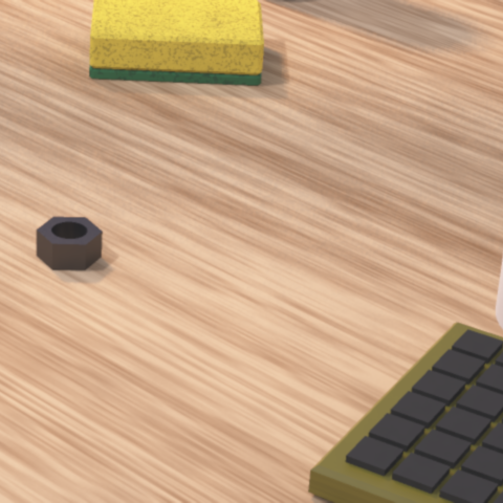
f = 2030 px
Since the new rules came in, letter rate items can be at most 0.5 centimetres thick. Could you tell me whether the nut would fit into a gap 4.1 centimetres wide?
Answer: yes
